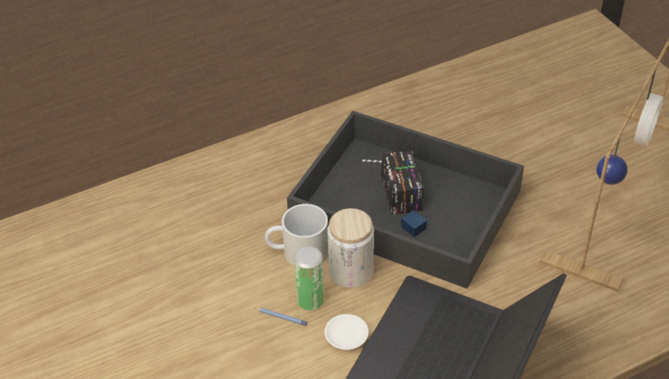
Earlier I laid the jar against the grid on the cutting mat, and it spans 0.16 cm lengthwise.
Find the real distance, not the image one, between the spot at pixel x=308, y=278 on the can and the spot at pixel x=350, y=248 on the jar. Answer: 0.1 metres.
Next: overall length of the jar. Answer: That 0.16 cm doesn't fit this picture. I'd estimate 0.16 metres.
